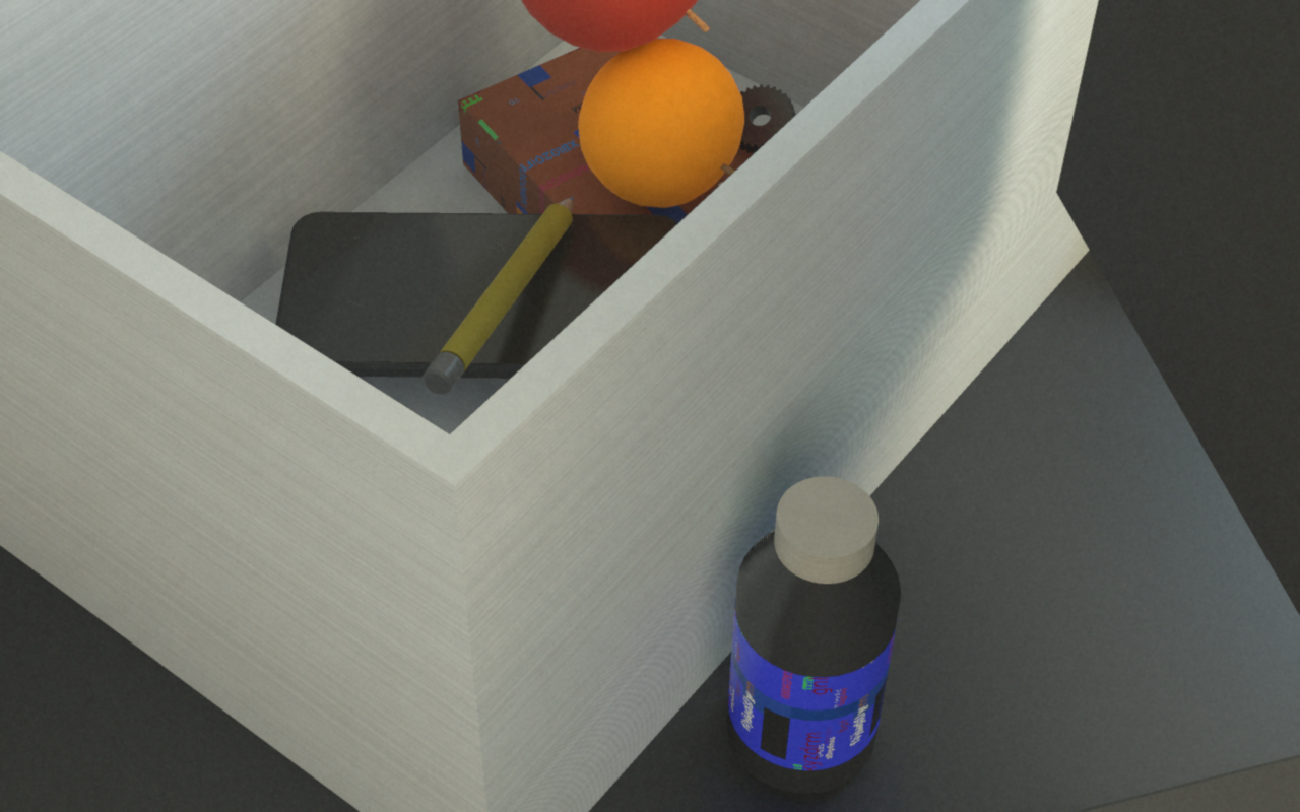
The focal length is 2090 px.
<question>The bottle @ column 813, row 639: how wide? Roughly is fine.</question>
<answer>That'd be about 5 cm.</answer>
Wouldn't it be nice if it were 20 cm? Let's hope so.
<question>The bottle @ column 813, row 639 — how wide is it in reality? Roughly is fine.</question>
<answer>Around 5 cm, I'd say.</answer>
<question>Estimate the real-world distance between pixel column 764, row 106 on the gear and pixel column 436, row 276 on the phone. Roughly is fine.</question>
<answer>About 15 cm apart.</answer>
